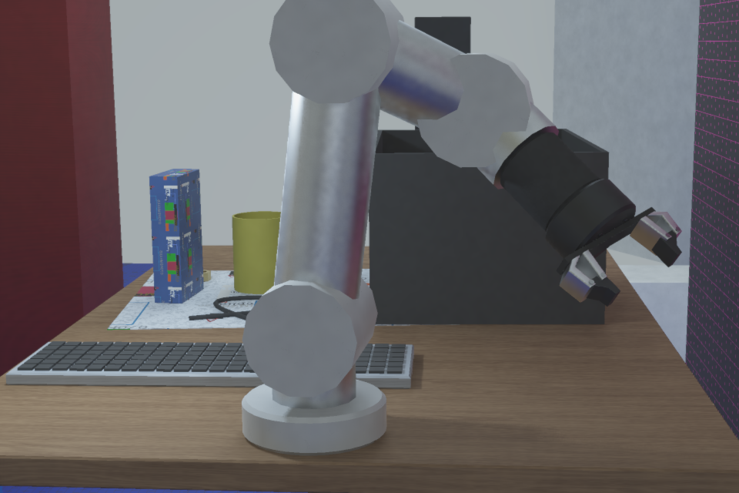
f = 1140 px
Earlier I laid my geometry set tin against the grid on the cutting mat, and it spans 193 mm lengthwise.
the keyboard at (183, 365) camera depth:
1227 mm.
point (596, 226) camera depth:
971 mm.
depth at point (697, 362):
1931 mm.
